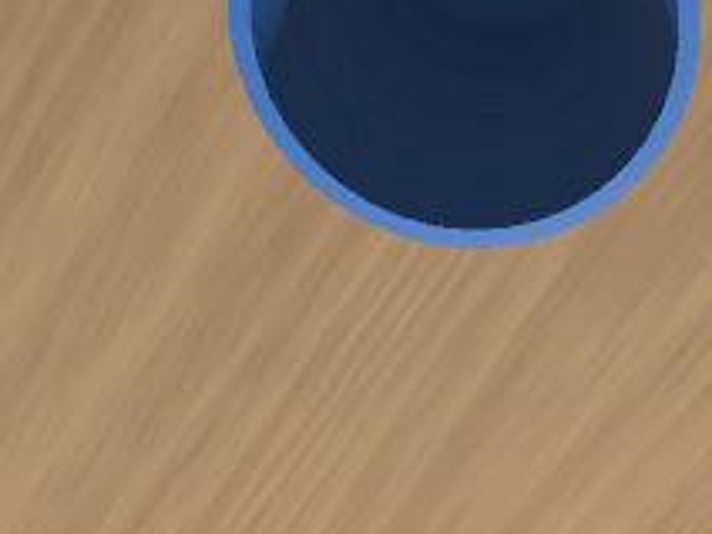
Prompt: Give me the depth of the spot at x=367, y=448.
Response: About 32.8 centimeters.

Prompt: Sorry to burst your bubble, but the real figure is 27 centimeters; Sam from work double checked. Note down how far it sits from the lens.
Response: 27 centimeters.

